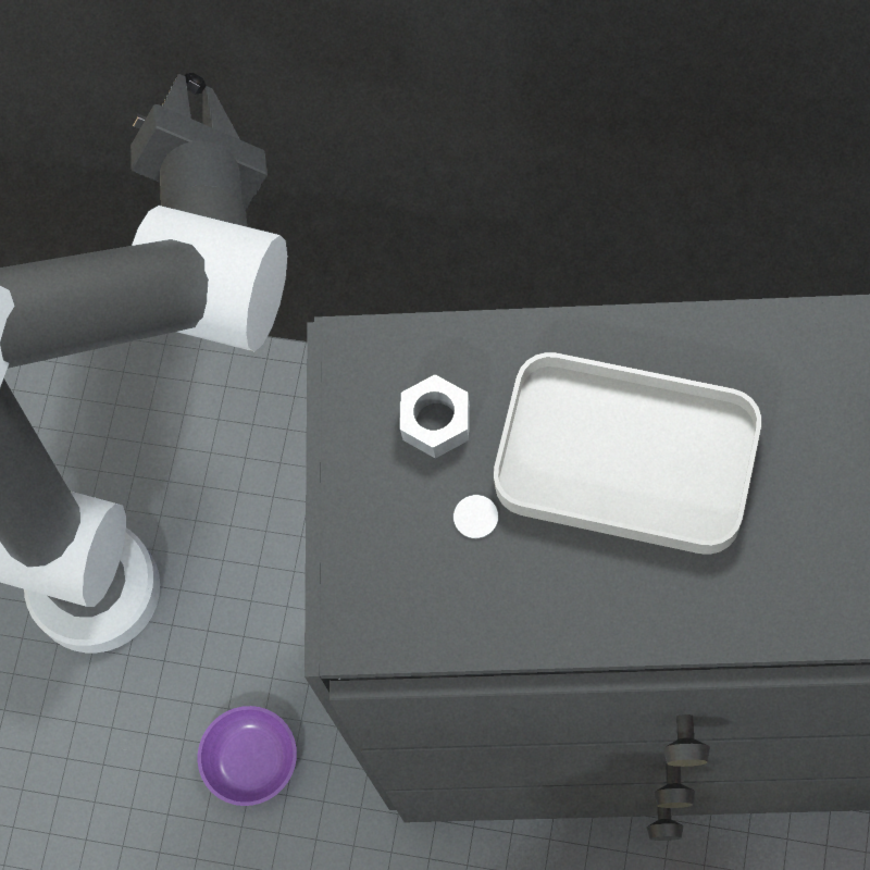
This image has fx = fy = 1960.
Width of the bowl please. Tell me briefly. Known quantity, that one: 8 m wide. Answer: 8 m can't be right. It looks like about 8 cm.
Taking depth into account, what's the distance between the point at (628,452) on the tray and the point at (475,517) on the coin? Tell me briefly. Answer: Looks like 9.6 cm.
